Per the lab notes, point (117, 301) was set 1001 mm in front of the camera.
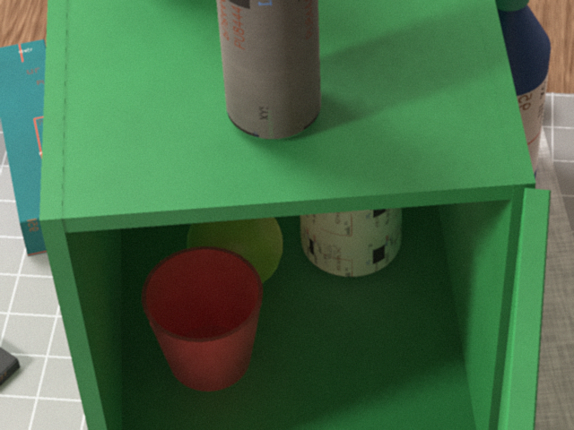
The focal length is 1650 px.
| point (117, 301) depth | 1001 mm. |
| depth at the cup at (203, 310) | 1005 mm. |
